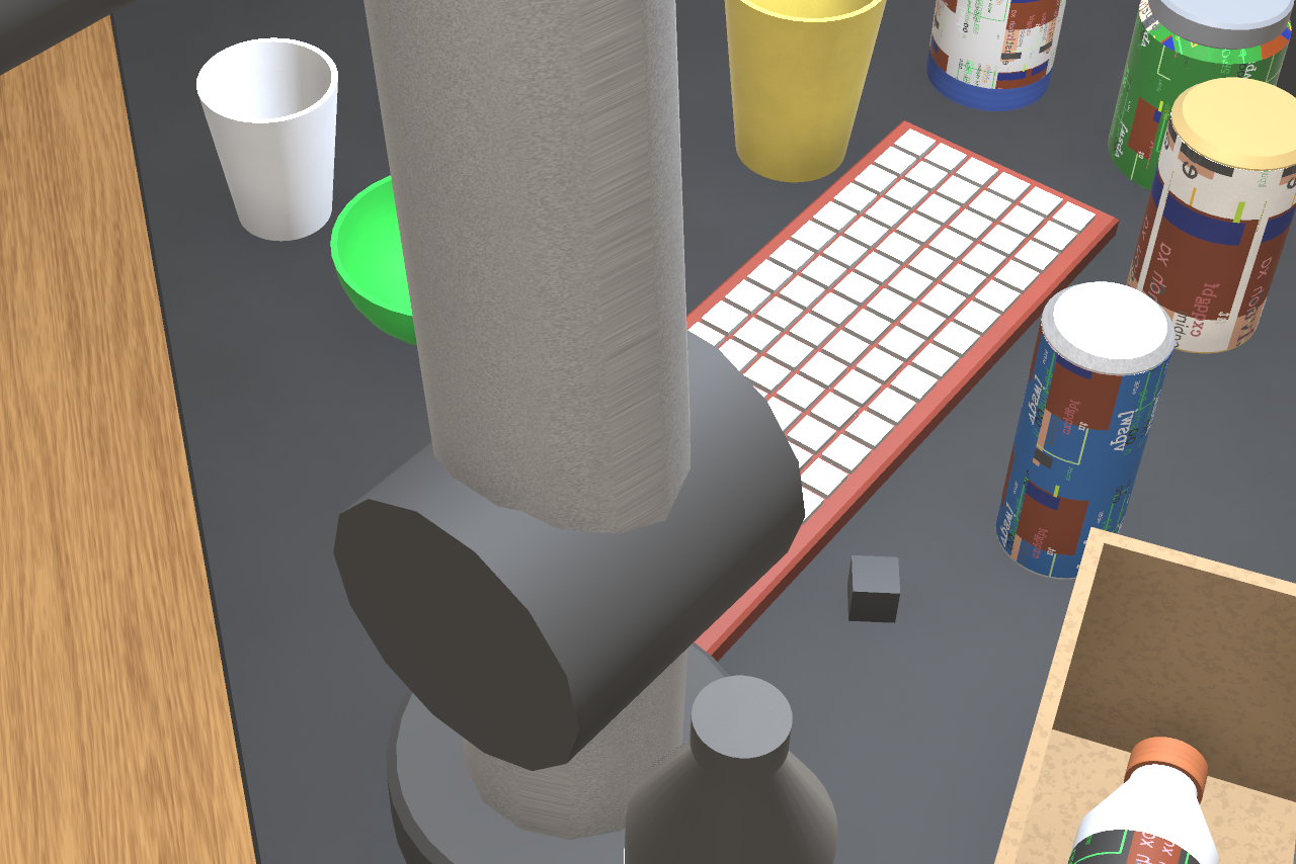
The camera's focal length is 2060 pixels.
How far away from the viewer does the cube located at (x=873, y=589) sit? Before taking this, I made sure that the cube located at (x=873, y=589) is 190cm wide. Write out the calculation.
190cm can't be right, so I'll go by the picture.
Real span ≈ 2.2 cm
Edges: (847, 588), (899, 590)
Span in pixels = √((899 − 847)² + (590 − 588)²) = 52 px
Depth = focal length × real span / span in pixels = 2060 × 2.2 / 52 = 87.2 cm
